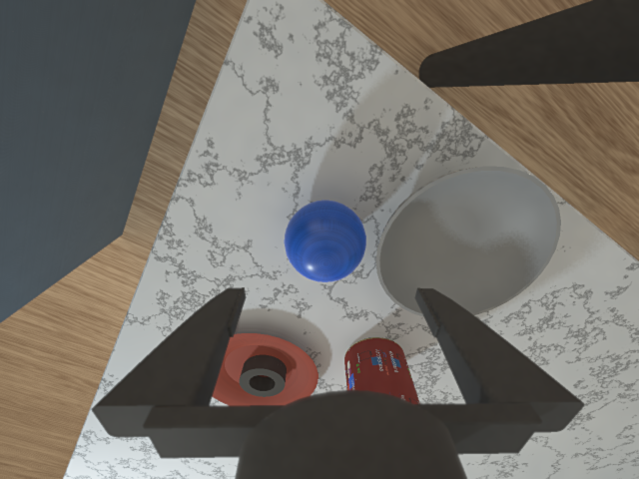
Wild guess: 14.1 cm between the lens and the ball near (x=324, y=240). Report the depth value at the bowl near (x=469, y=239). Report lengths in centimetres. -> 25.3 cm or so.
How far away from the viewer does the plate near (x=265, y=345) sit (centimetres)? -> Estimated at 32.3 cm.
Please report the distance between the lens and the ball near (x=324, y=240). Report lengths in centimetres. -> Estimated at 18.8 cm.
